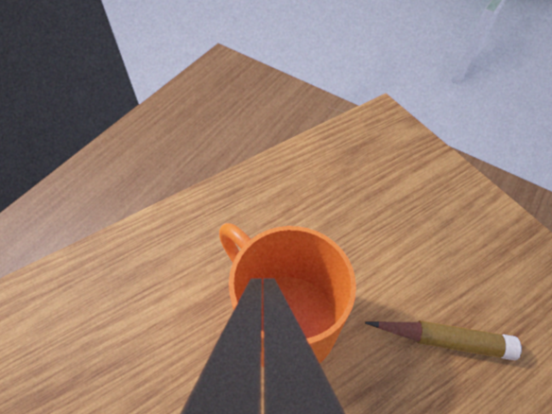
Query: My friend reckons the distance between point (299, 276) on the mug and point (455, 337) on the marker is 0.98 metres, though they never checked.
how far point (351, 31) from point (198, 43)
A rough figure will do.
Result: 0.76 metres
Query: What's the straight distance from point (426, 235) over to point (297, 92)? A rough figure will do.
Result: 0.22 metres
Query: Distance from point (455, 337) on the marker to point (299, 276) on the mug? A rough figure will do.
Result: 0.12 metres
